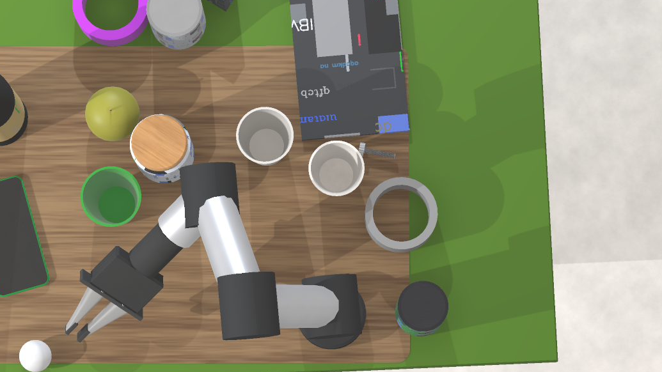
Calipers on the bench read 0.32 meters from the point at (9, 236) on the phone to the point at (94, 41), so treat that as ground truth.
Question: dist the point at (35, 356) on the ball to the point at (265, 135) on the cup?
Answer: 0.47 meters

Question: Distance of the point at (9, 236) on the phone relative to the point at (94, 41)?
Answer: 0.32 meters

